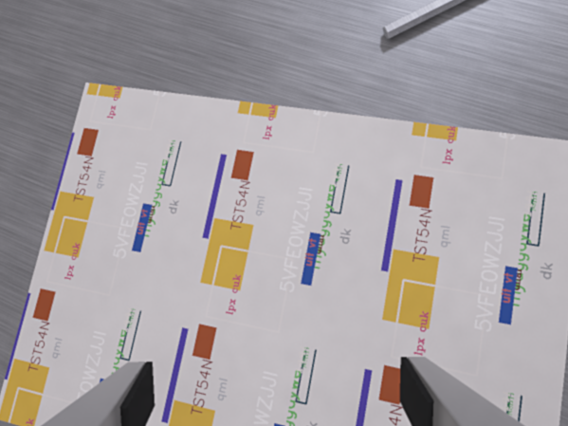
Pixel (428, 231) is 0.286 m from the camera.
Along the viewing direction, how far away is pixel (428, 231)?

0.286 m

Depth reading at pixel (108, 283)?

~0.314 m

